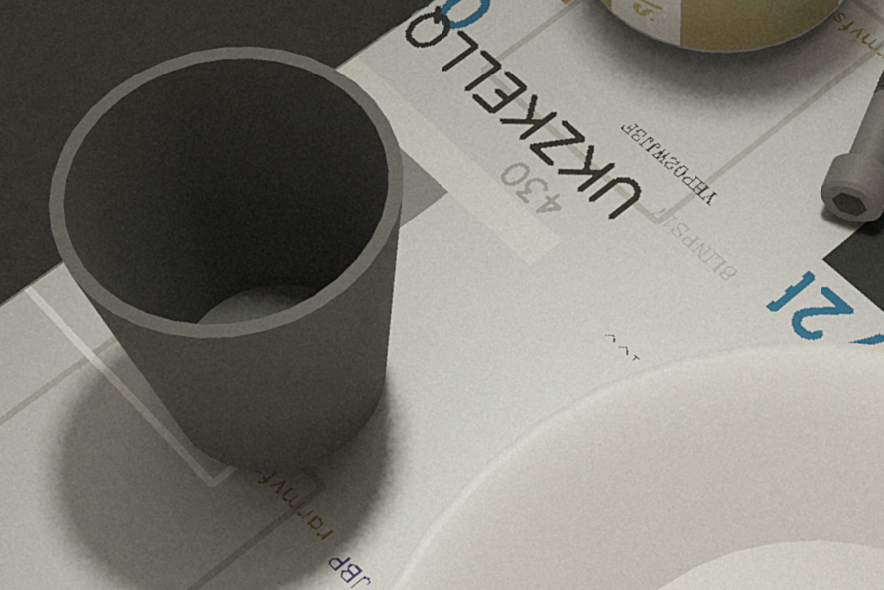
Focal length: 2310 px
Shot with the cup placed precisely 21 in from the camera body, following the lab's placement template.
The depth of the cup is 21 in.
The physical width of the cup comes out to 2.7 in.
